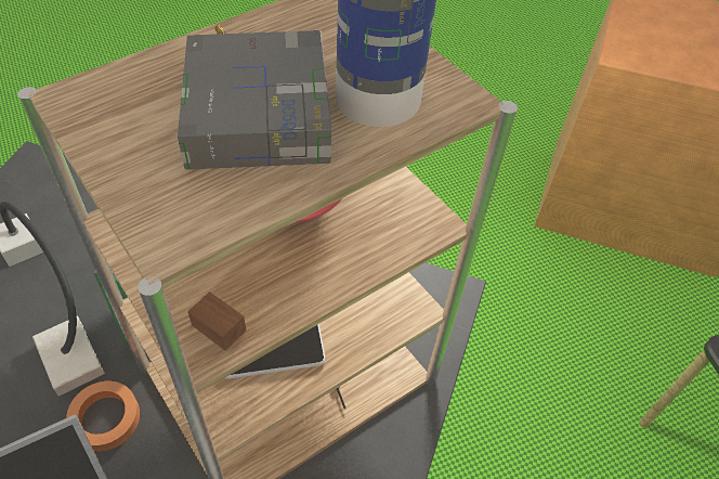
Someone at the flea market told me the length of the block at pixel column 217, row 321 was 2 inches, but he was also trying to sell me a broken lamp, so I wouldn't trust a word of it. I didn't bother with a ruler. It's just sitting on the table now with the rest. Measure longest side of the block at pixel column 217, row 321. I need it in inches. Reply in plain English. Along its longest axis, the block at pixel column 217, row 321 measures 2.3 inches.
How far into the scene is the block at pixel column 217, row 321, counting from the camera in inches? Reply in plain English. Seen from the camera, the block at pixel column 217, row 321 lies at a depth of 28.6 inches.
